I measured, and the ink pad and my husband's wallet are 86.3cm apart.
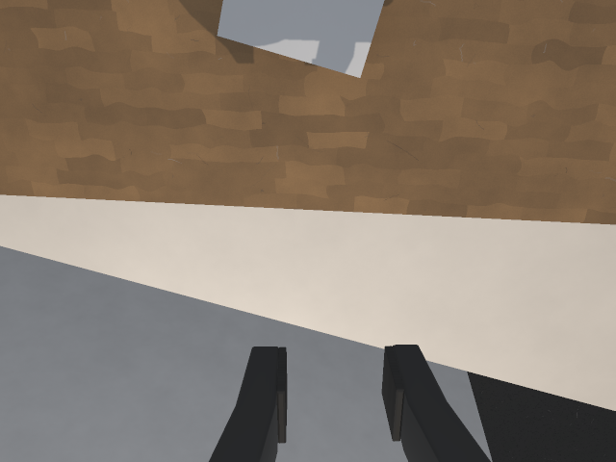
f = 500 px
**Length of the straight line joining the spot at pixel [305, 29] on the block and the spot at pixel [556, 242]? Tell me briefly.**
About 25.9cm.

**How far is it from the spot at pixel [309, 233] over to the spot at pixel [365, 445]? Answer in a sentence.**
The distance is about 40.1cm.

